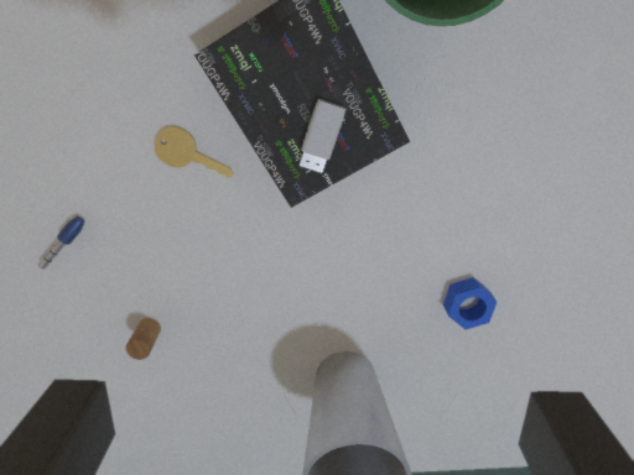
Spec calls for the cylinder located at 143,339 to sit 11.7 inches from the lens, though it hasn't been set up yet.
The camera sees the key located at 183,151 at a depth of 13.1 inches.
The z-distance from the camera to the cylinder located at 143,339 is 14.3 inches.
